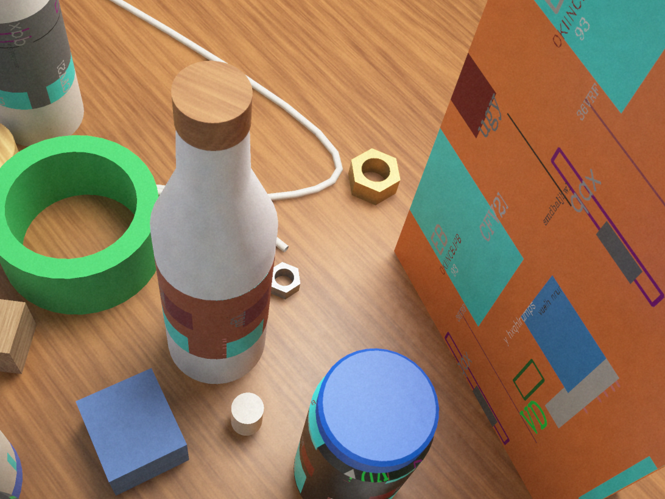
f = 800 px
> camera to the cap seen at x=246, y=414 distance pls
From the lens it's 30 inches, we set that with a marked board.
30 inches
